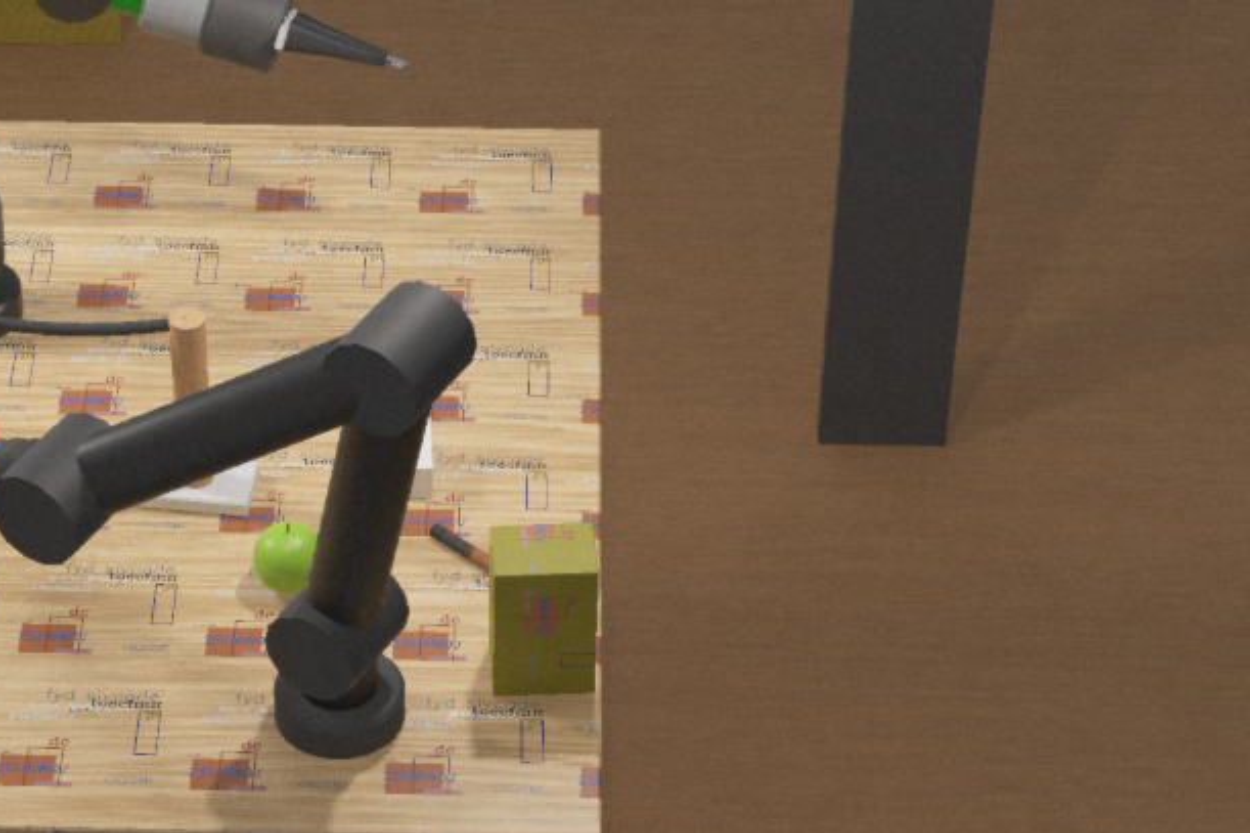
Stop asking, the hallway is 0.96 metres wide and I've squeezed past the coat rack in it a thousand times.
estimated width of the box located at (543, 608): 0.08 metres.
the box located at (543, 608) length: 0.14 metres.
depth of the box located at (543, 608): 2.94 metres.
